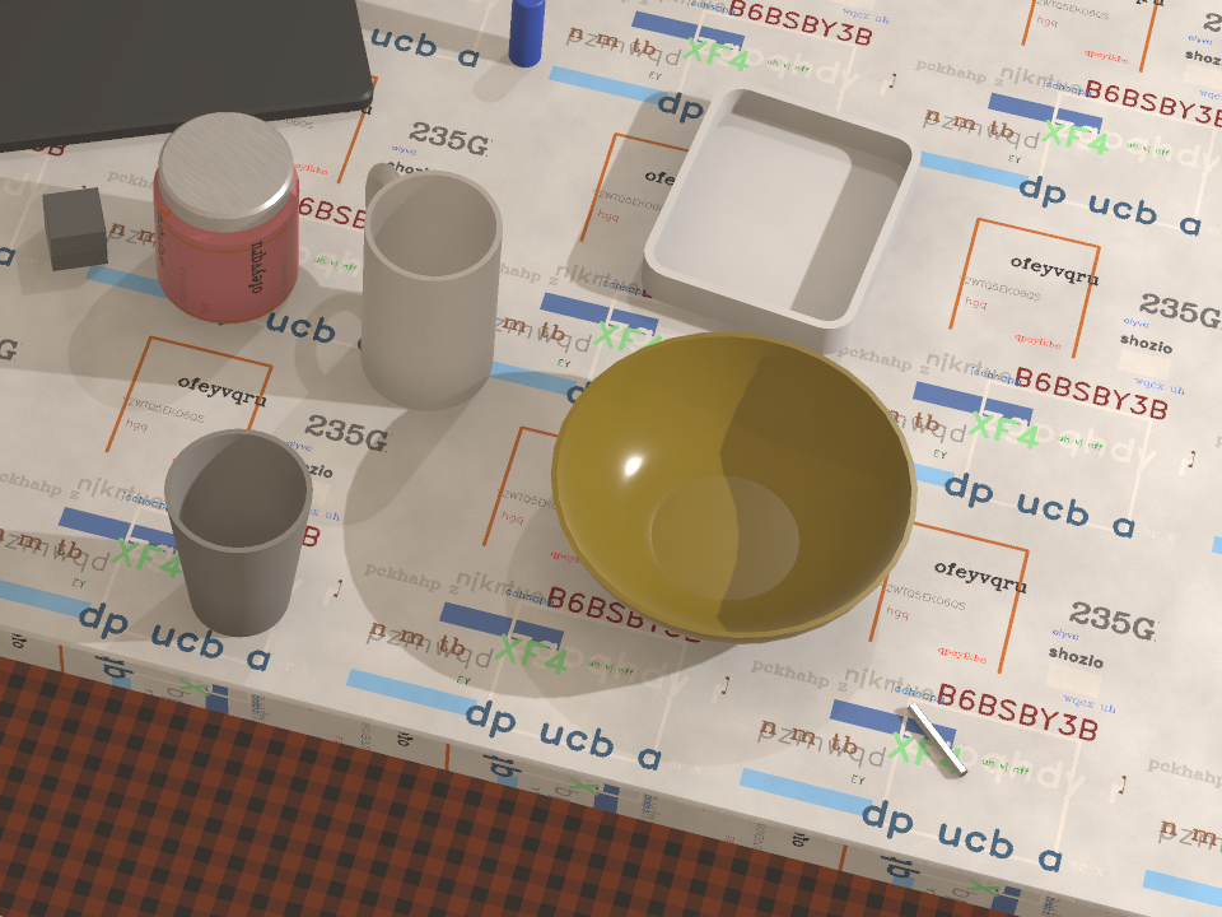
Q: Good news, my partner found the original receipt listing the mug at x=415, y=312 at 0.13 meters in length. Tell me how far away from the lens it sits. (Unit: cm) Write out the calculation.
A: Physical size ≈ 13.0 cm (given)
Opposite edges: (426, 410), (435, 171)
Size in pixels = sqrt((435 - 426)^2 + (410 - 171)^2) = 239 px
Focal length ≈ 4290 px
Distance = focal length * physical size / size in pixels = 4290 * 13.0 / 239 = 233.3 cm
